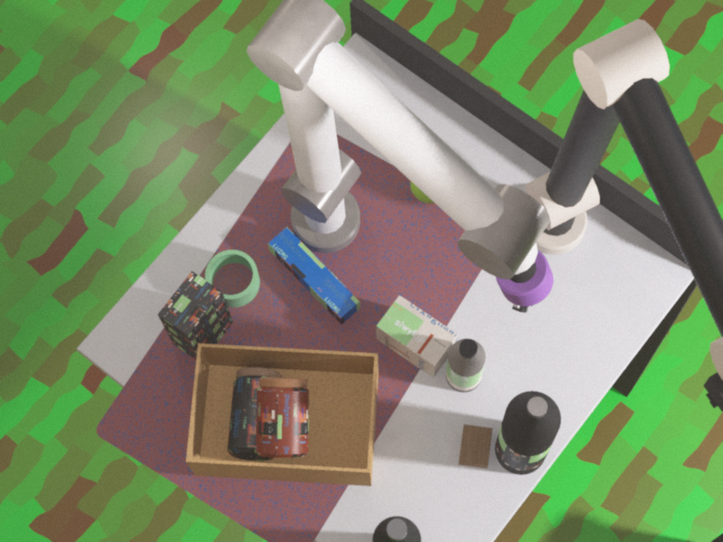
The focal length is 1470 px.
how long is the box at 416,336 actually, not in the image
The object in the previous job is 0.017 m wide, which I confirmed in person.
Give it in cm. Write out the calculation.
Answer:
Distance ~ 249.0 cm
Edges: (384, 314), (447, 357)
Apparent size = sqrt((447 - 384)**2 + (357 - 314)**2) = 76 px
Physical size = distance * apparent size / focal length = 249.0 * 76 / 1470 = 12.9 cm
